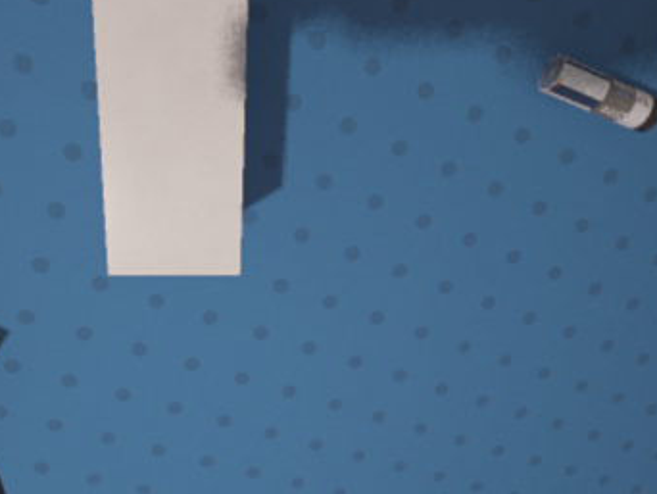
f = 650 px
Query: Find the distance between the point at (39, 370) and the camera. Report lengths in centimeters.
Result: About 34.7 centimeters
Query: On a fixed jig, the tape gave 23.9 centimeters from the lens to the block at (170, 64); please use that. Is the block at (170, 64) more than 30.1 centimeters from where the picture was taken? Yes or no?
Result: No
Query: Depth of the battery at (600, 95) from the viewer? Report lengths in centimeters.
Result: About 34.9 centimeters
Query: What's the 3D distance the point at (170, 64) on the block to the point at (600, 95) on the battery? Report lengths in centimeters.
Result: About 22.3 centimeters
